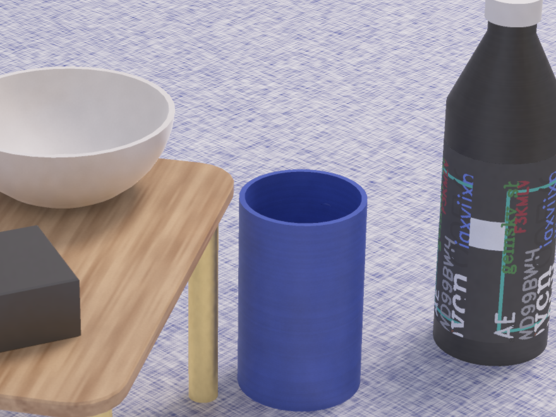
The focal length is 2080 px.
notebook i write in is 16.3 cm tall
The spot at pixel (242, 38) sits 158.9 cm from the camera.
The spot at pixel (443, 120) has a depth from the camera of 145.8 cm.
